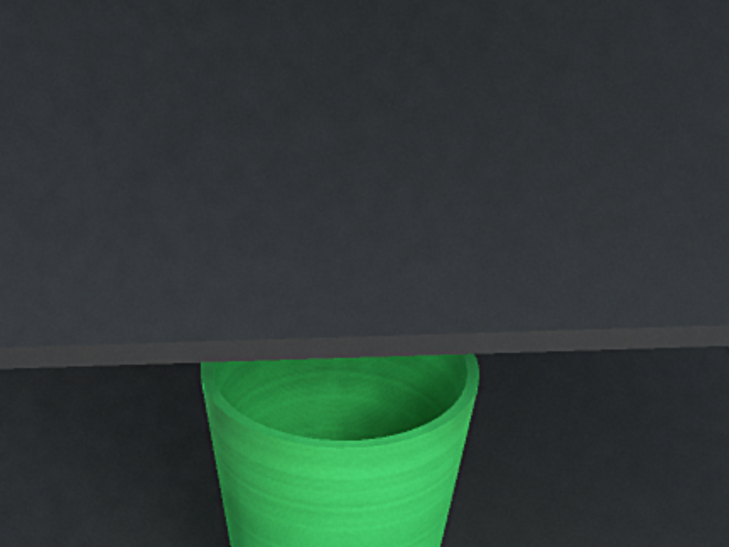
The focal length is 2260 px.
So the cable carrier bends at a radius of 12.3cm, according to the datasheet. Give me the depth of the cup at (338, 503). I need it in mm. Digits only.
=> 552
